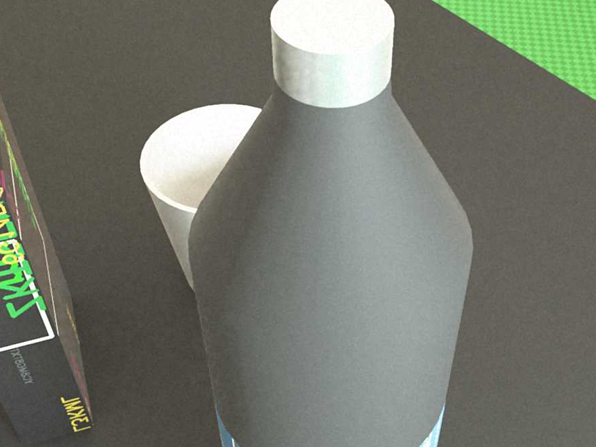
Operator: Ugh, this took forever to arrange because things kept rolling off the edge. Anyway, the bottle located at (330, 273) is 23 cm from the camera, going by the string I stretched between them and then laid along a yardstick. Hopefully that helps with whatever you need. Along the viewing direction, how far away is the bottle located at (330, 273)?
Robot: 23 cm
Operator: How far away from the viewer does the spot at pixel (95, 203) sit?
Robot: 60.4 cm
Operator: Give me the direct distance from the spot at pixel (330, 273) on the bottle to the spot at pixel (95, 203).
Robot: 40.2 cm
